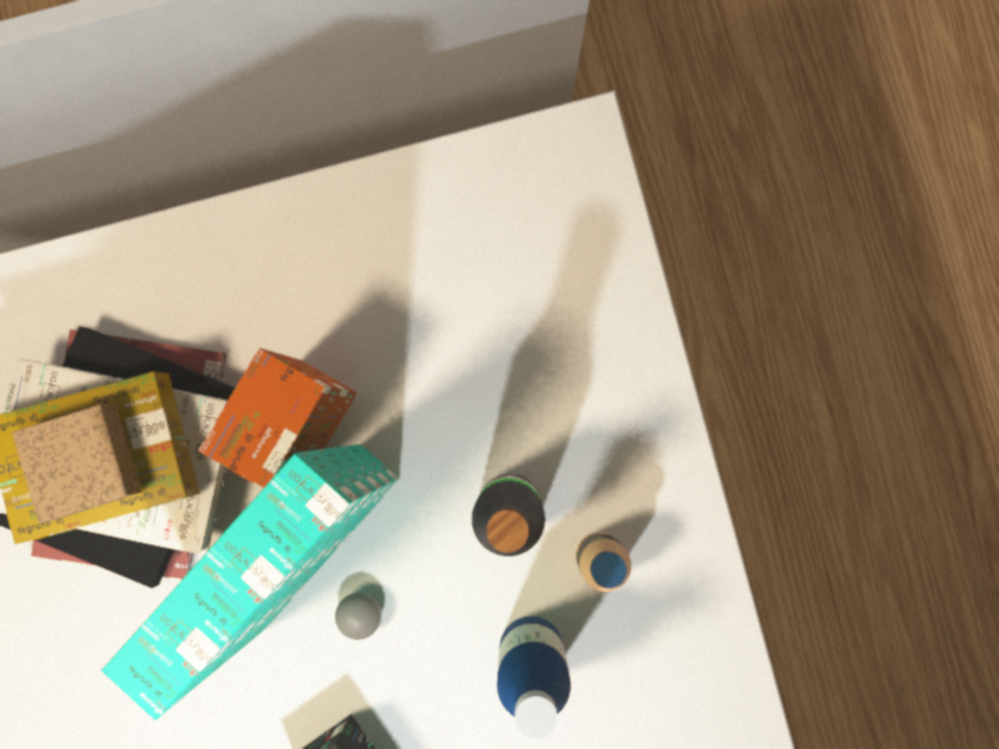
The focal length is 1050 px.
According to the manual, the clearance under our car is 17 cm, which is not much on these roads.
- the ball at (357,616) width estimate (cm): 4.2
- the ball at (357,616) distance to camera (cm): 94.1
